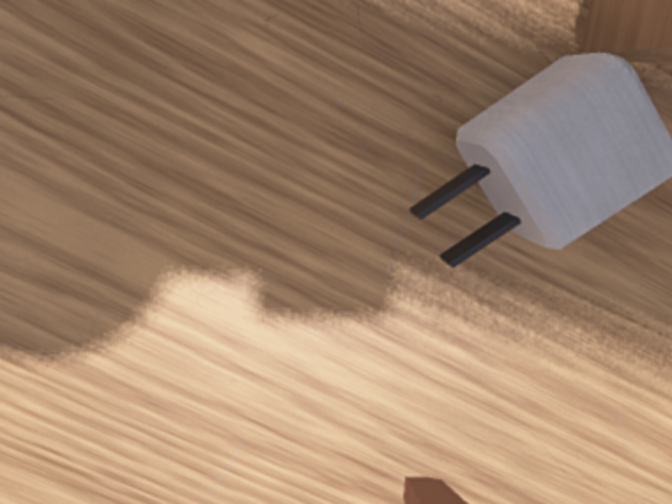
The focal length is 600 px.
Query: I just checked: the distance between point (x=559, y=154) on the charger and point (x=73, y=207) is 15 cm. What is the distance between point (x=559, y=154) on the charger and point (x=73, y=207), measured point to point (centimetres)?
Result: 15 cm
